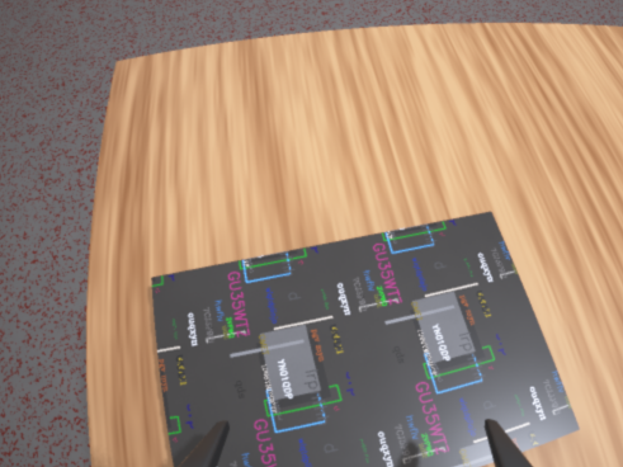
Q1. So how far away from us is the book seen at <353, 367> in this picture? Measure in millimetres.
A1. 222mm

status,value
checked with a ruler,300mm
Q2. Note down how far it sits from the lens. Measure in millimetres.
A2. 300mm

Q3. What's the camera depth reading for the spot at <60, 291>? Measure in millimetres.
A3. 1730mm

